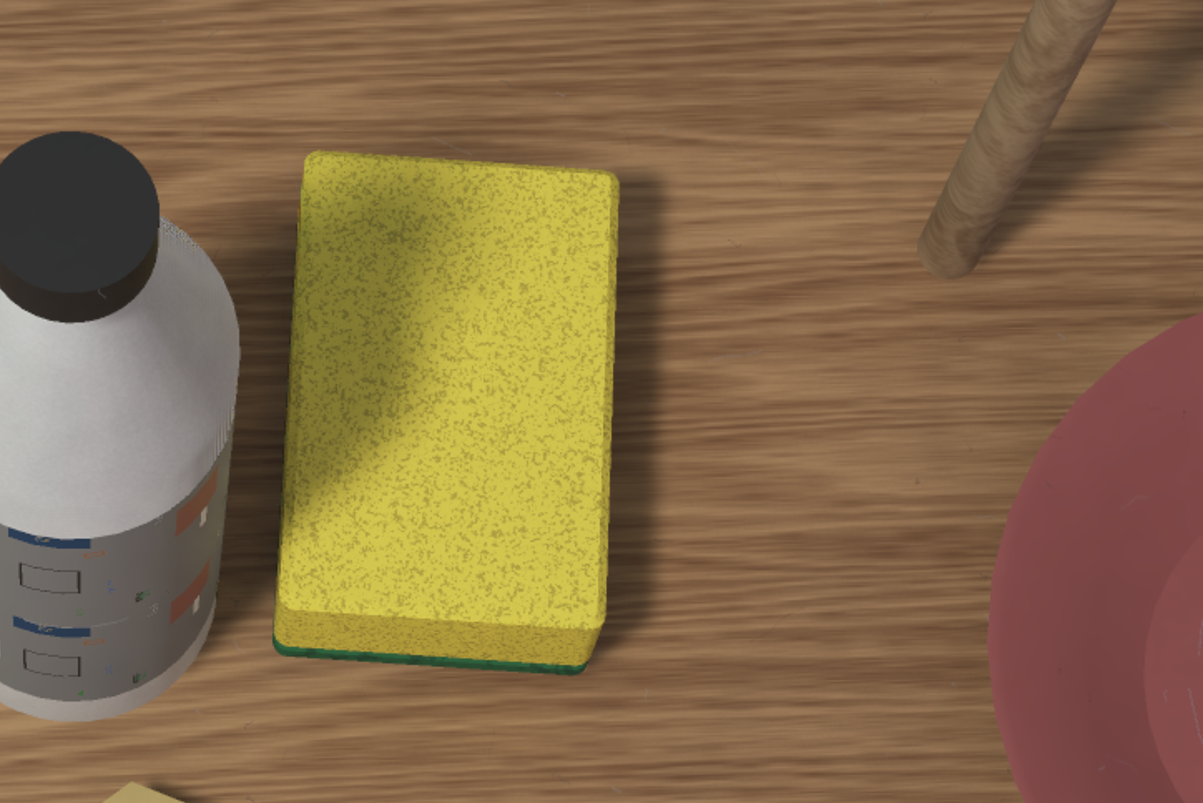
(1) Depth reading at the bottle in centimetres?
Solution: approx. 70.5 centimetres
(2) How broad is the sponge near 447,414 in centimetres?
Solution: approx. 6.8 centimetres
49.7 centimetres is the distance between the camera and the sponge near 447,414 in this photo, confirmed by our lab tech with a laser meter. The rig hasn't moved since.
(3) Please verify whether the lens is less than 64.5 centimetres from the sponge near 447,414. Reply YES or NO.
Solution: YES
